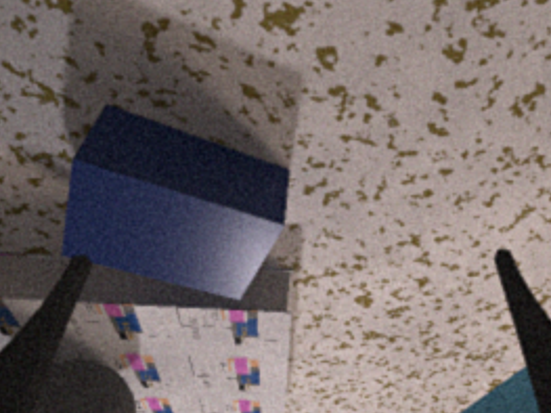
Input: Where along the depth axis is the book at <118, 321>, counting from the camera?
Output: 21.4 centimetres.
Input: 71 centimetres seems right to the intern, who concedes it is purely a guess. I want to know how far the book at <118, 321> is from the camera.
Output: 21.4 centimetres.
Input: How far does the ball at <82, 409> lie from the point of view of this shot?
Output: 20.7 centimetres.
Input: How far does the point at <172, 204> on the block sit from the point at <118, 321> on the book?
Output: 8.8 centimetres.
